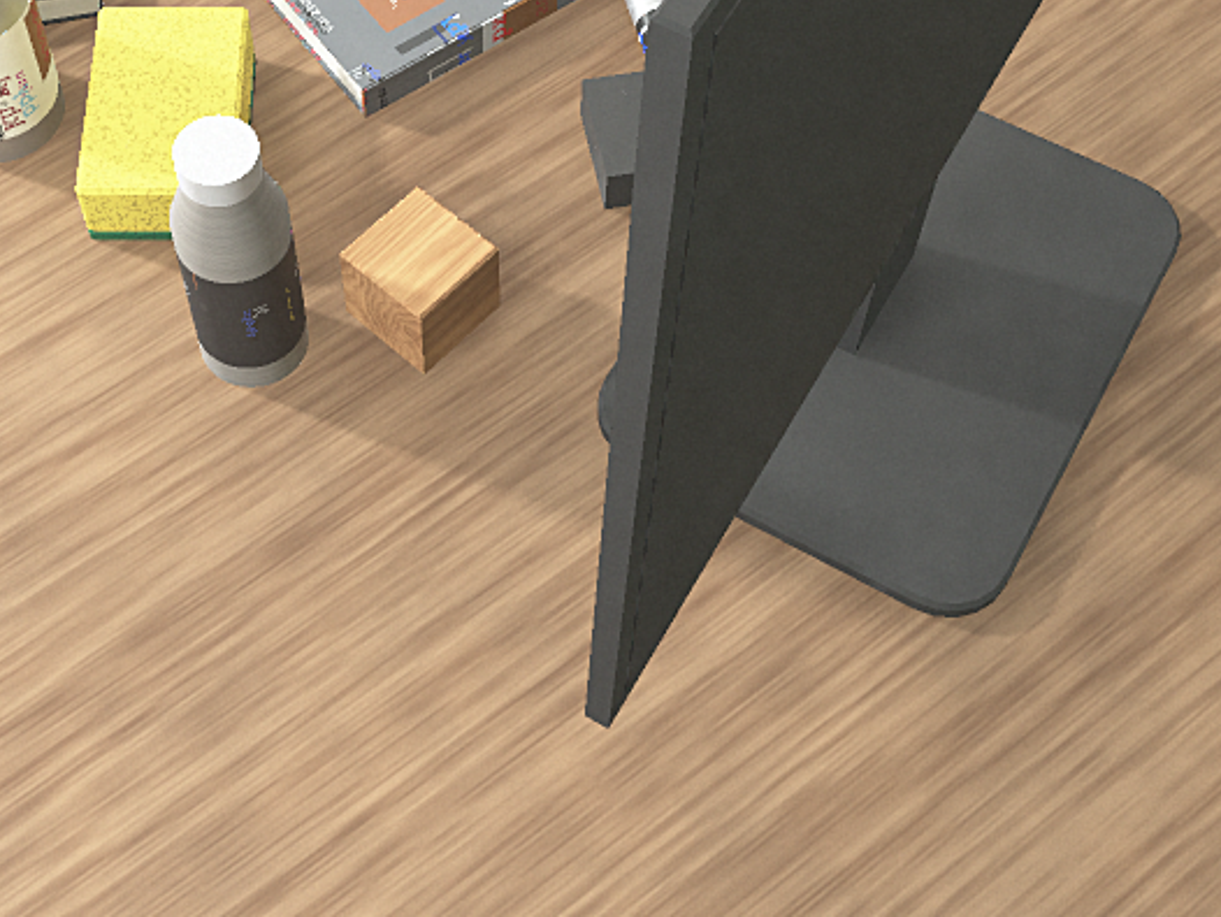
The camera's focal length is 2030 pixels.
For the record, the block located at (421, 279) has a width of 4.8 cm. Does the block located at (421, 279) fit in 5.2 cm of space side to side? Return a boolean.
True
